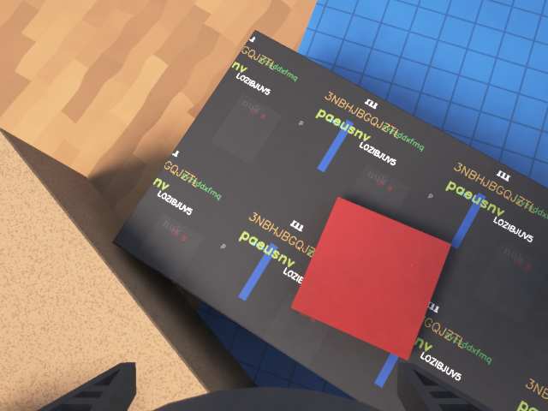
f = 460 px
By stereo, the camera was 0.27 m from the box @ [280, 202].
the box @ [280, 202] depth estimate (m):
0.27
